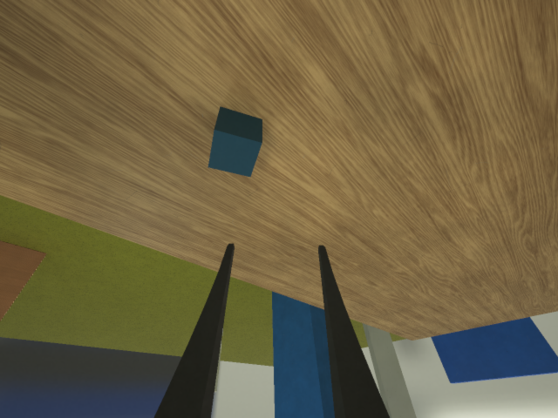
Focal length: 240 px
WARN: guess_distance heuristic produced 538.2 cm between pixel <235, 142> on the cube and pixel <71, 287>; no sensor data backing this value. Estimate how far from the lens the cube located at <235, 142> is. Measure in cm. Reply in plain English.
Maybe 16.1 cm.

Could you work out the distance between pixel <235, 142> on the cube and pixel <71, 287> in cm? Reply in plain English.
About 252.4 cm.

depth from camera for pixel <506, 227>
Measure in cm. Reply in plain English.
31.2 cm from the camera.

